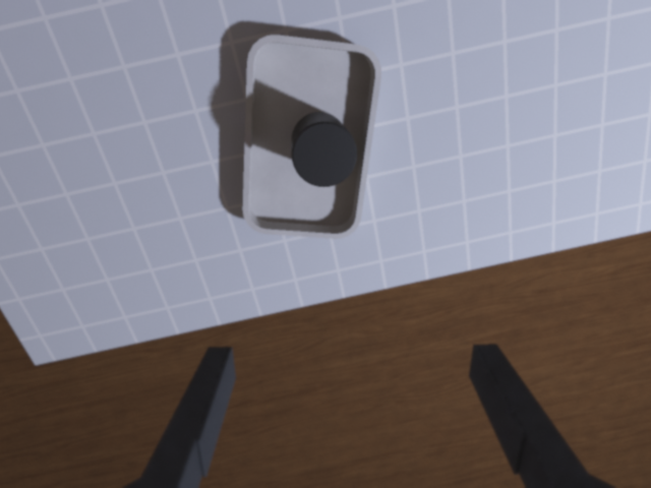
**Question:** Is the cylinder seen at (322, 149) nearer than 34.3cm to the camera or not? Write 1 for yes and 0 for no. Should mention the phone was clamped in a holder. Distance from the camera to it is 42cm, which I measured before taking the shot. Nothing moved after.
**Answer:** 0.

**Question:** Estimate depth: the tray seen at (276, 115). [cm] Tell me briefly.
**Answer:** The tray seen at (276, 115) sits 48.6cm from the camera.

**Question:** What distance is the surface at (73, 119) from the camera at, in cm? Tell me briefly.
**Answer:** The surface at (73, 119) sits 47.5cm from the camera.

